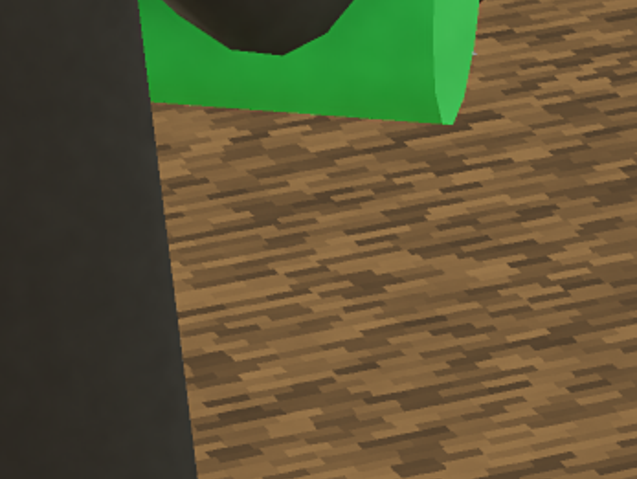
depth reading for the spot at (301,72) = 53 in
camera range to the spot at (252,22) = 52 in
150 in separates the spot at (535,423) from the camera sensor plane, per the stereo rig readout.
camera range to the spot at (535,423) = 150 in
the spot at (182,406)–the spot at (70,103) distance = 5 in
